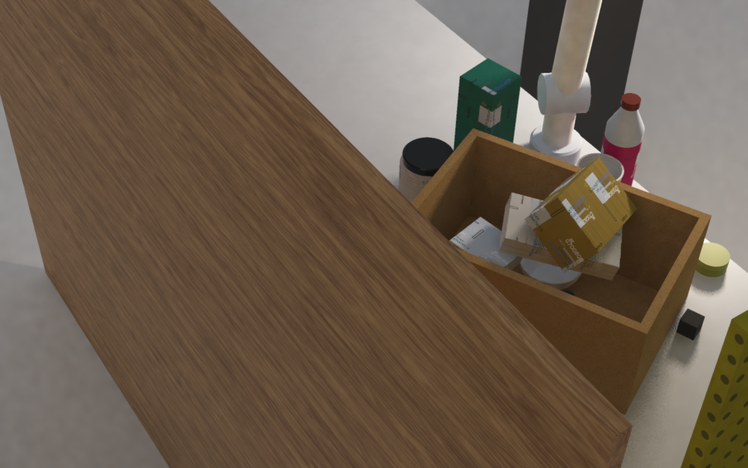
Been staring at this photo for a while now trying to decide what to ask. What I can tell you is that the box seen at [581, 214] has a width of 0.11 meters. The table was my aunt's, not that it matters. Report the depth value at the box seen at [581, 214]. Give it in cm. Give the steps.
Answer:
Physical size ≈ 11.0 cm (as stated)
Edges: (559, 185), (604, 245)
Size in the image = √((604 − 559)² + (245 − 185)²) = 75 px
Focal length ≈ 1170 px
Distance = focal length × physical size / size in the image = 1170 × 11.0 / 75 = 171.6 cm
